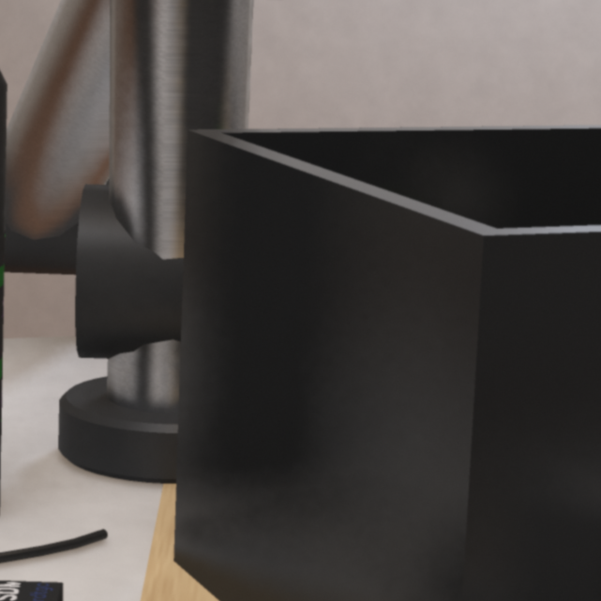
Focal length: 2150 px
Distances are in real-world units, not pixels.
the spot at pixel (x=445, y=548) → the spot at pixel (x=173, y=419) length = 17 inches
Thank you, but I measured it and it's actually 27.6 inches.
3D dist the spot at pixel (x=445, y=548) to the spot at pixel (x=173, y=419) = 27.6 inches
